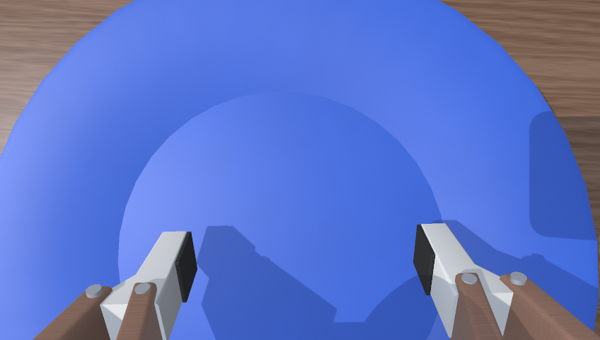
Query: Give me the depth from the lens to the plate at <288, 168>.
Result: 0.184 metres
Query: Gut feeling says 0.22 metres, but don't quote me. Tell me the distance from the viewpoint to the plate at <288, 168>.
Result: 0.184 metres
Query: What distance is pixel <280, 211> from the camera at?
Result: 0.183 metres
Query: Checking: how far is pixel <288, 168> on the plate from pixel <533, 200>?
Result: 0.099 metres
